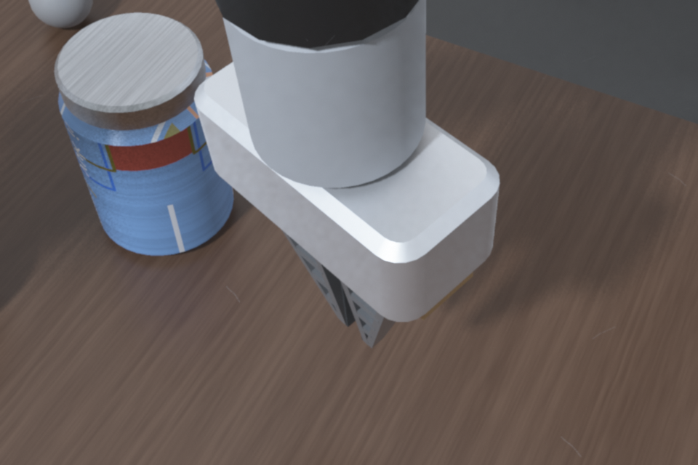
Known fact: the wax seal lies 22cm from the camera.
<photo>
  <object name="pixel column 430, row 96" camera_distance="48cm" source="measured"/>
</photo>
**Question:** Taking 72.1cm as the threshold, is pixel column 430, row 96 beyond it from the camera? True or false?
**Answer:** False

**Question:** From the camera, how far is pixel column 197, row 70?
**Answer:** 35.5cm

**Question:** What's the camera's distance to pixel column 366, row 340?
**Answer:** 30cm

